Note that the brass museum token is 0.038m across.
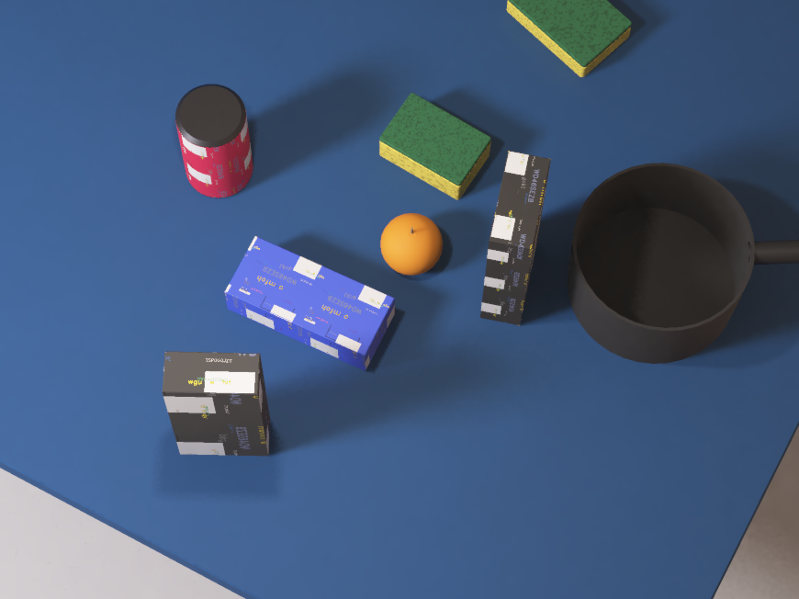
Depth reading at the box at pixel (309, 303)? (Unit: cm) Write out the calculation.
True span ≈ 7.4 cm
Endpoints: (293, 338), (325, 267)
Apparent span = √((325 - 293)² + (338 - 267)²) = 78 px
Focal length ≈ 2150 px
Depth = focal length · true span / apparent span = 2150 · 7.4 / 78 = 204.0 cm
